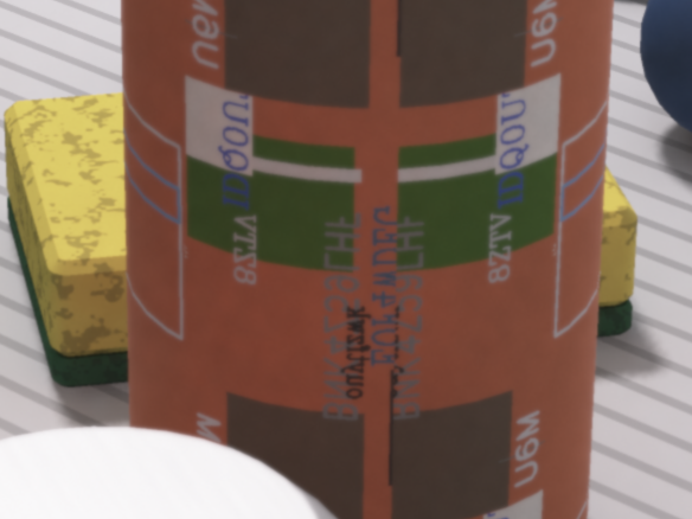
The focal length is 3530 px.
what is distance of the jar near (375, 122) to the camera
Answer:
Maybe 520 mm.
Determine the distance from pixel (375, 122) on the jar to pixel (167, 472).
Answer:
That's roughly 166 mm.
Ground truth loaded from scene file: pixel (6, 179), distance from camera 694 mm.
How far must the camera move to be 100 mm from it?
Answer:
That would be 594 mm.
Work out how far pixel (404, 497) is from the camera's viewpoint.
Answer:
That's 552 mm.
